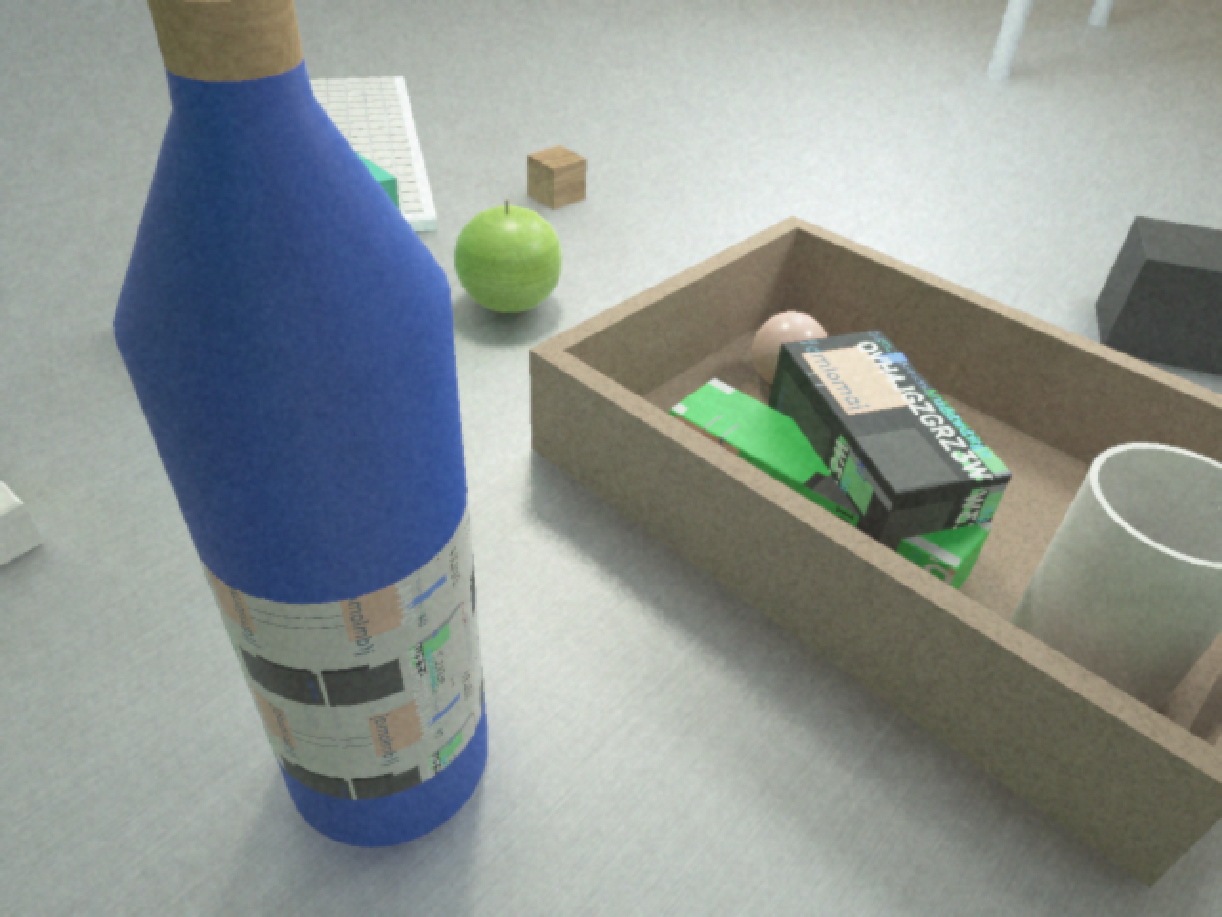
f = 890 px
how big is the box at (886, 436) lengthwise Approx. 14 cm
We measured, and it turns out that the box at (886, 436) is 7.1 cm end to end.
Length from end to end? 7.1 cm
